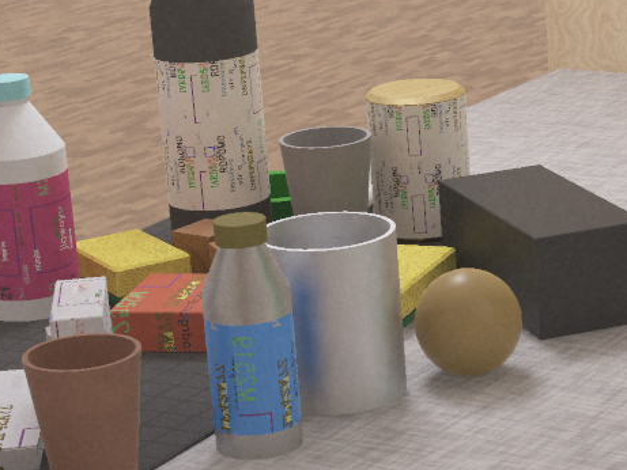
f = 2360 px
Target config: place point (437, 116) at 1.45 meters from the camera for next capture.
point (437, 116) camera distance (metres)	1.72
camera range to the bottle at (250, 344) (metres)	1.33
